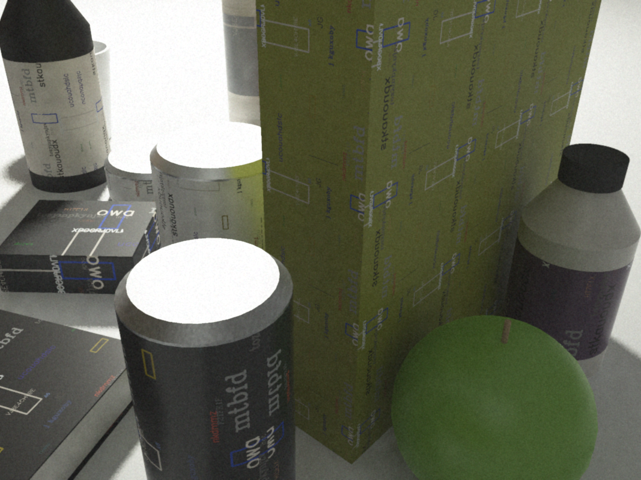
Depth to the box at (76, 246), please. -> Depth: 40.9 cm.
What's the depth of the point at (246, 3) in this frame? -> That's 58.8 cm.
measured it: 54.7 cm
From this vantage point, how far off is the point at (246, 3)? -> 54.7 cm.
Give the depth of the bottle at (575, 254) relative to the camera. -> 28.9 cm from the camera.
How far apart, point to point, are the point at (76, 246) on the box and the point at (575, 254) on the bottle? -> I get 27.2 cm.
